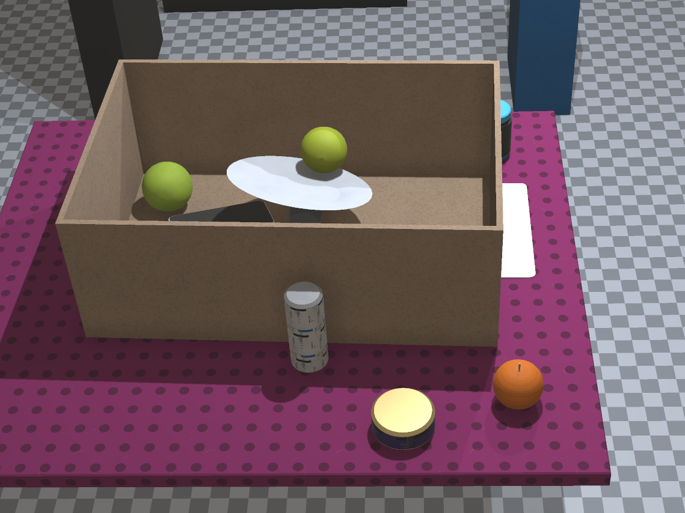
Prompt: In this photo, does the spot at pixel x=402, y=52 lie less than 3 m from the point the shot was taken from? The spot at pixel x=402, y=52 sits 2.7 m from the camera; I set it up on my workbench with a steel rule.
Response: Yes

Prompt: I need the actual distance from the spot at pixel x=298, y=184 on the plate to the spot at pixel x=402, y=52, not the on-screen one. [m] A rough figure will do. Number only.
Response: 1.3

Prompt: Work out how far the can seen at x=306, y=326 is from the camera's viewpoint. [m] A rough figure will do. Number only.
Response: 1.3

